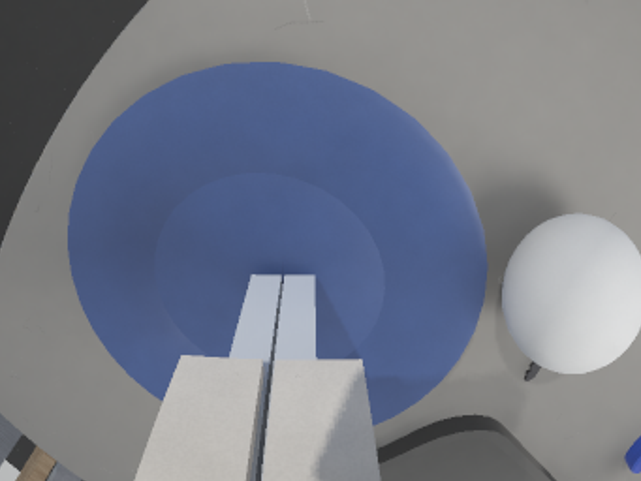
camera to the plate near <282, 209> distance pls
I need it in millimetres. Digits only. 120
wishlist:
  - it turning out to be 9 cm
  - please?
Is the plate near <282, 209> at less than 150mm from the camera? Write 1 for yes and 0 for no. 1
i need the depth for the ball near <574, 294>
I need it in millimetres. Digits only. 81
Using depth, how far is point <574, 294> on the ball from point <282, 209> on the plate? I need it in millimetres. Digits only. 97
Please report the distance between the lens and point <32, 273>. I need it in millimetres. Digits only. 141
